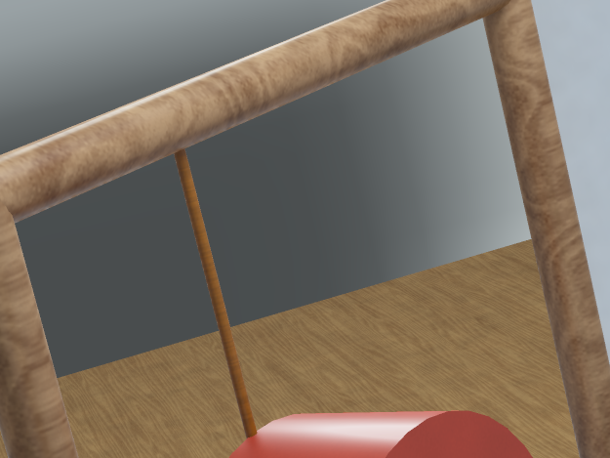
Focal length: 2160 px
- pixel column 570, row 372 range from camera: 669 mm.
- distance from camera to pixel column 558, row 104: 1091 mm.
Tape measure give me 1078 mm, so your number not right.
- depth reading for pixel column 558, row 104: 1078 mm.
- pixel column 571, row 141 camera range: 1075 mm.
